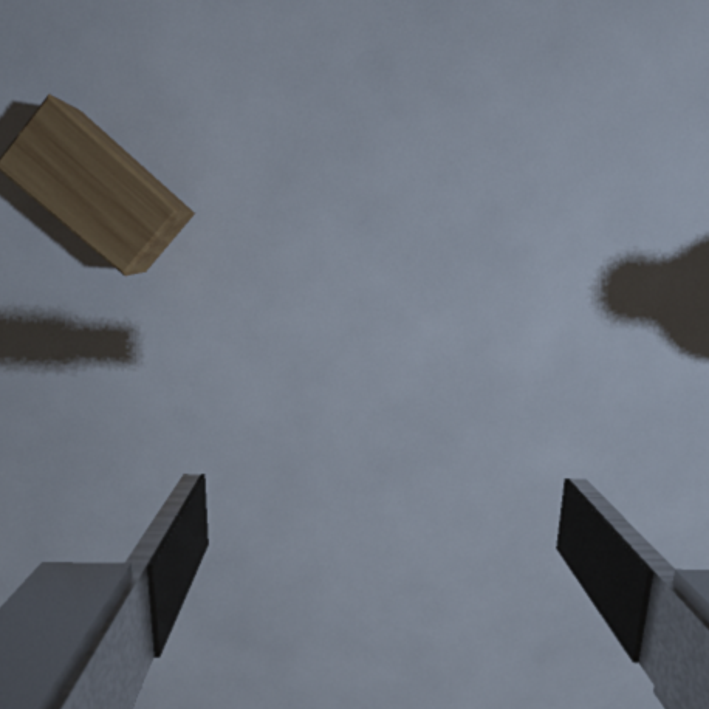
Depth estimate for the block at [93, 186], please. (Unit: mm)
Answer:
209 mm
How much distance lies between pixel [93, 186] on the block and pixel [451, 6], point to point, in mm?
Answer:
173 mm
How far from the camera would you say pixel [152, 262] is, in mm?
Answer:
242 mm
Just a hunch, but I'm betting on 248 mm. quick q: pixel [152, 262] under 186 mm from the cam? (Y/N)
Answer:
N
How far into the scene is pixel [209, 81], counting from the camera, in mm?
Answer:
231 mm
